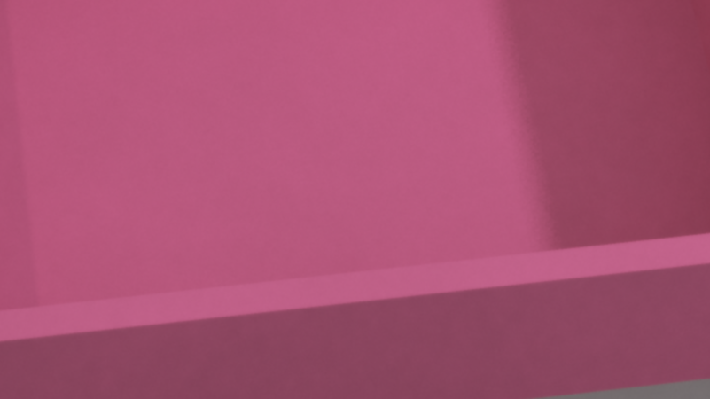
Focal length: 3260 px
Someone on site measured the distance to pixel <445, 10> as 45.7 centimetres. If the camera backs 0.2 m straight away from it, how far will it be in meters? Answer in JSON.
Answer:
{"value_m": 0.657}
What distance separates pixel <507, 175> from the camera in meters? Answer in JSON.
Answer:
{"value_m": 0.441}
